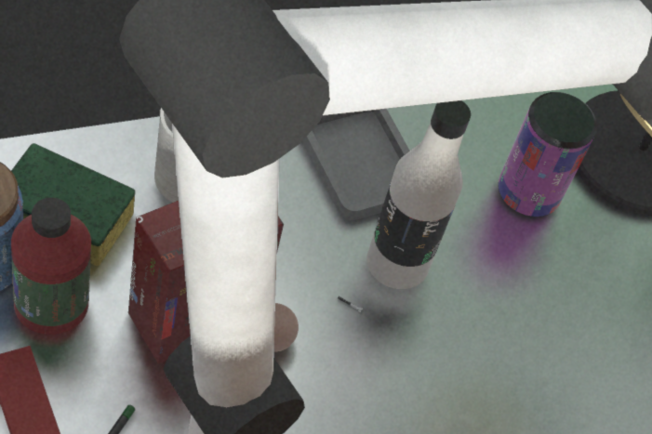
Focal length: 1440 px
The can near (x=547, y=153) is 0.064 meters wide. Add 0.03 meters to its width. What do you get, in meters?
0.094 meters
